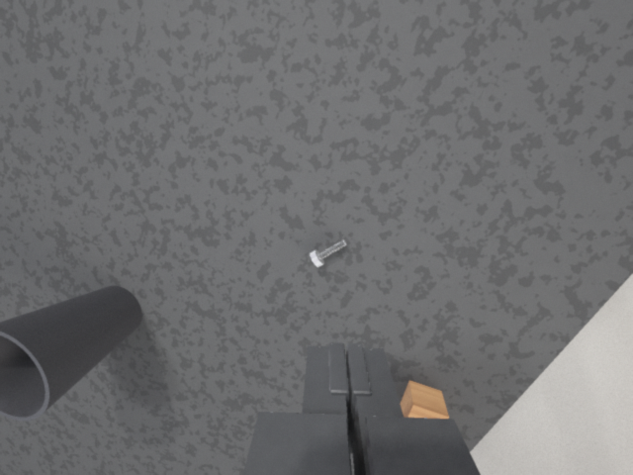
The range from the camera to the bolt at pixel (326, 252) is 21.8 centimeters.
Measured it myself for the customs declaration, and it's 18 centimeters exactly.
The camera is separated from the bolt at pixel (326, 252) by 18 centimeters.
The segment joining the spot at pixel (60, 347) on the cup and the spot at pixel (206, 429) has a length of 13.2 centimeters.
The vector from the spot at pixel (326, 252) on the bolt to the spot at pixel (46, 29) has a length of 21.9 centimeters.
